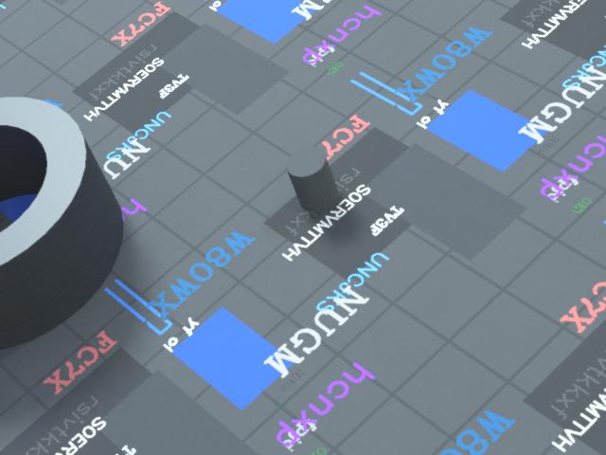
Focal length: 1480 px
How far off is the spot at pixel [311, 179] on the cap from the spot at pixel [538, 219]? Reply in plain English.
Straight-line distance, the spot at pixel [311, 179] on the cap to the spot at pixel [538, 219]: 98 millimetres.
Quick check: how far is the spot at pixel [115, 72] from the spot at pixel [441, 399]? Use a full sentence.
The Euclidean distance from the spot at pixel [115, 72] to the spot at pixel [441, 399] measures 278 millimetres.
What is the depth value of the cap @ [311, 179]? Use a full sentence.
In camera coordinates, the cap @ [311, 179] has a depth of 637 millimetres.
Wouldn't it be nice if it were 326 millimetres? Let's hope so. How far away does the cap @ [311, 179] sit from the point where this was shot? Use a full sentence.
Along the camera's viewing axis, the cap @ [311, 179] is 637 millimetres out.
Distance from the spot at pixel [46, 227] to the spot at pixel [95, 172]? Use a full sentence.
Taking depth into account, the spot at pixel [95, 172] and the spot at pixel [46, 227] are 43 millimetres apart.
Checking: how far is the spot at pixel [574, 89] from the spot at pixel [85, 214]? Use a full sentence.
Going straight from the spot at pixel [574, 89] to the spot at pixel [85, 214] covers 224 millimetres.
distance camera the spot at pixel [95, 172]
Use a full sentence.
The distance from the camera to the spot at pixel [95, 172] is 652 millimetres.
